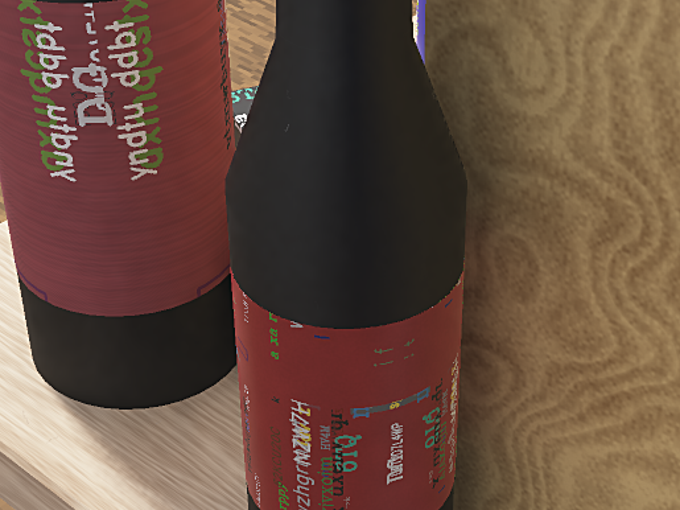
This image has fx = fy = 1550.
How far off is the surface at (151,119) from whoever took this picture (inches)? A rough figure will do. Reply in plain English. The depth is 18 inches.
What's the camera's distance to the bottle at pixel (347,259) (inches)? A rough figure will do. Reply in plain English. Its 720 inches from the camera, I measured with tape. That 720 inches doesn't fit this picture. I'd estimate 14 inches.
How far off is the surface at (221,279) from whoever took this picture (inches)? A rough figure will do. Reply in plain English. It's roughly 20 inches from the lens.
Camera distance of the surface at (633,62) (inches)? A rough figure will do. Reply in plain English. Its depth is about 14 inches.
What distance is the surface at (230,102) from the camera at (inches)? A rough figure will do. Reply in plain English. Roughly 20 inches.
